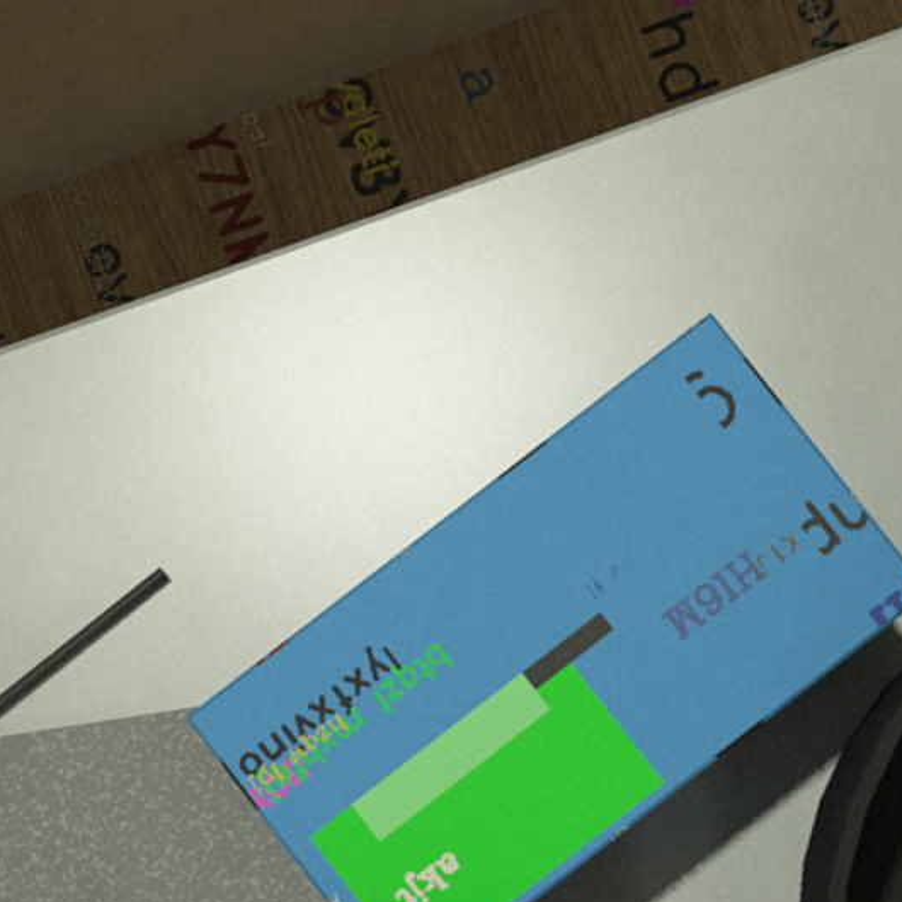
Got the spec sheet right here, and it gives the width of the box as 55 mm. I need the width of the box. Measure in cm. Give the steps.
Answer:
Actual span: about 5.5 cm (given)
No estimate is needed, so the answer is 5.5 cm.
